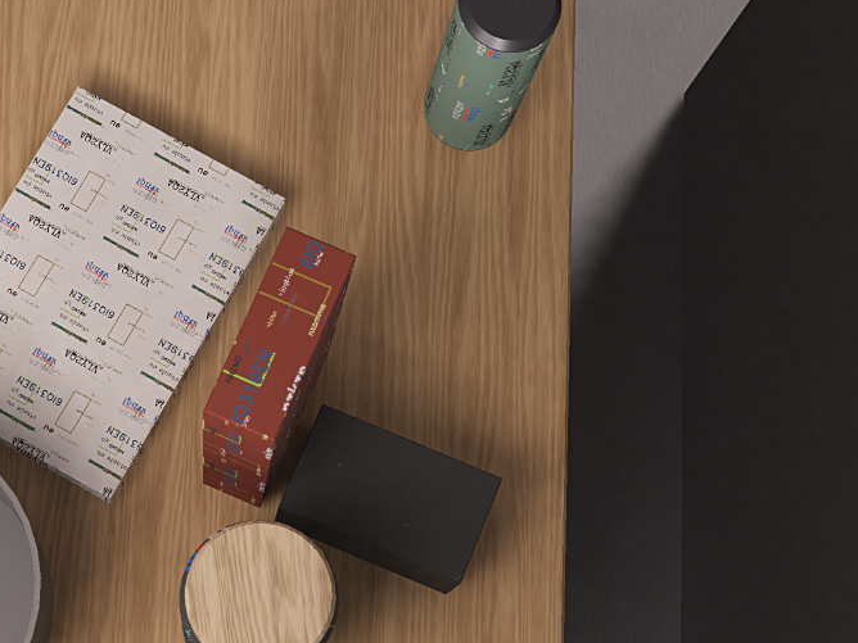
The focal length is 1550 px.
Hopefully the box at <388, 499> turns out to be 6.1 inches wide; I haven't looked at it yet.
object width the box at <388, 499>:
2.7 inches
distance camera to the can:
31.1 inches
